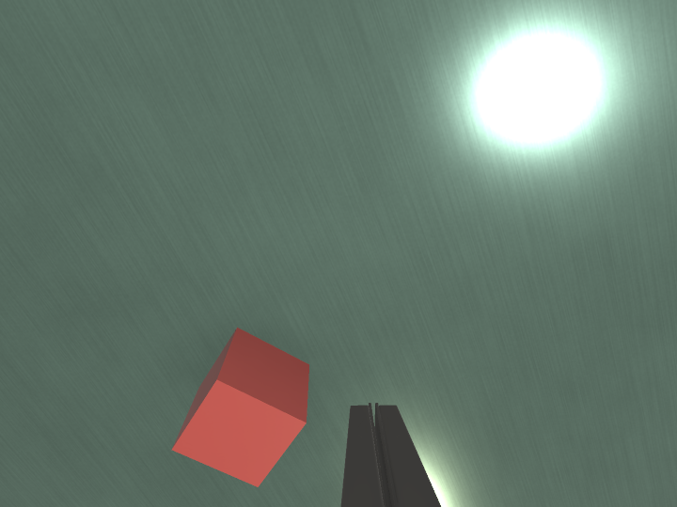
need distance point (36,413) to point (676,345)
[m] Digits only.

0.215

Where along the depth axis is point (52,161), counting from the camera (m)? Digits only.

0.113

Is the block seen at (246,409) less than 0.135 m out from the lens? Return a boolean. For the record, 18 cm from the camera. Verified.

False

